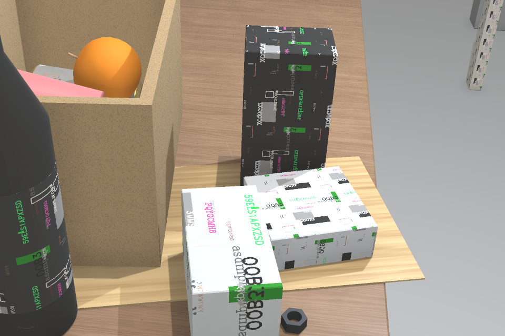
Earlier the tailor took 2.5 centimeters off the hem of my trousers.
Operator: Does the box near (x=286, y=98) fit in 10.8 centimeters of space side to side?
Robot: yes
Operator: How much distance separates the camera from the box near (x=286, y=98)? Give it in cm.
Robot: About 66.3 centimeters from the camera.
